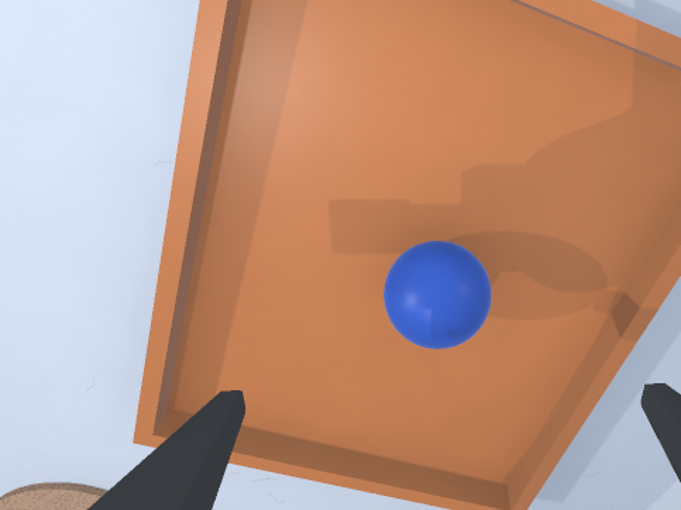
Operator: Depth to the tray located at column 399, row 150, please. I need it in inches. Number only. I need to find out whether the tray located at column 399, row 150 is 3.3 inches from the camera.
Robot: 7
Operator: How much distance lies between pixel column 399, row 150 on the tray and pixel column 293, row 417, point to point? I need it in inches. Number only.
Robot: 5.5
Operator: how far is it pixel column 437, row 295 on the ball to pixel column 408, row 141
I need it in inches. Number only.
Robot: 2.2
